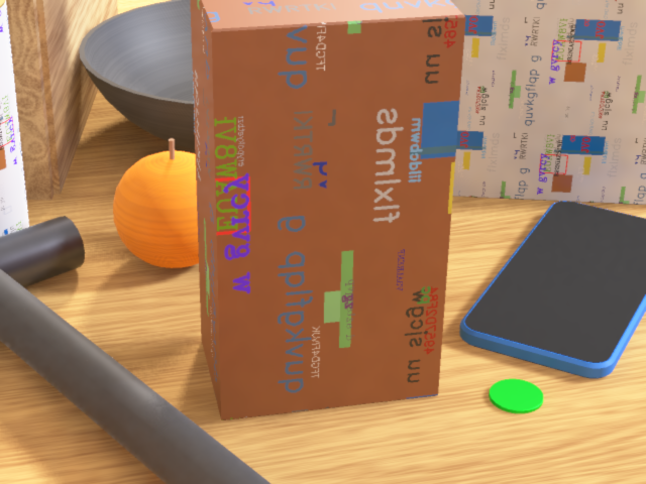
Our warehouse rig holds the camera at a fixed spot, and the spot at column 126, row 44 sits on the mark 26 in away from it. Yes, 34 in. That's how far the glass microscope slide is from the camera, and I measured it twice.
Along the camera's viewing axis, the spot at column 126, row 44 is 26 in out.
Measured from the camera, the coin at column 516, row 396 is 17.7 in away.
